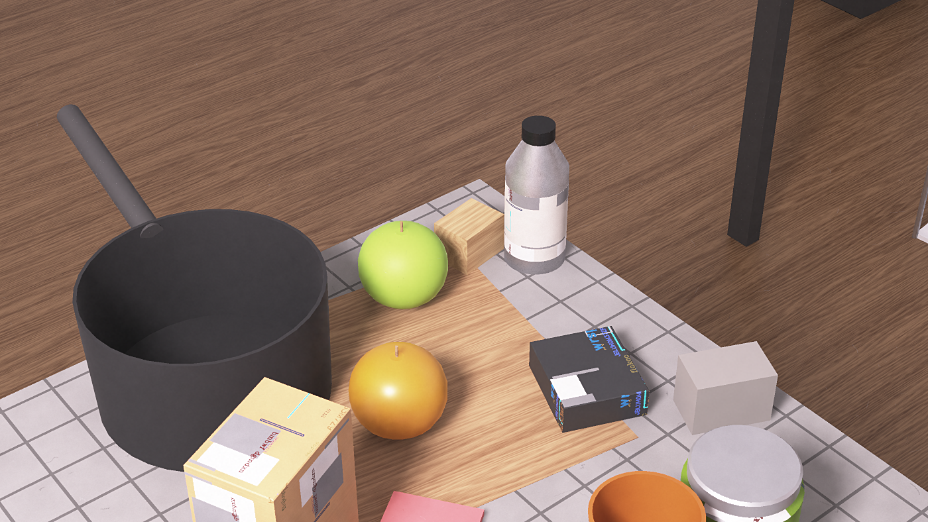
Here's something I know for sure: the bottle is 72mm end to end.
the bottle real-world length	72mm
